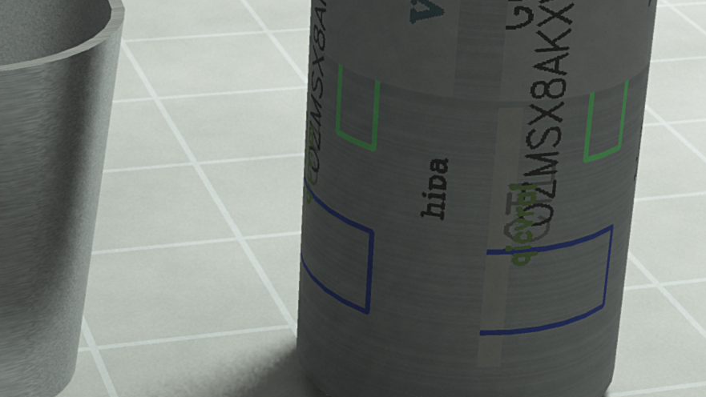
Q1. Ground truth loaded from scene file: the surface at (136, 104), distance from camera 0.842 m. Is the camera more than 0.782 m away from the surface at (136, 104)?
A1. yes

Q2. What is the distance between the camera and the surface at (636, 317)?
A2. 0.697 m

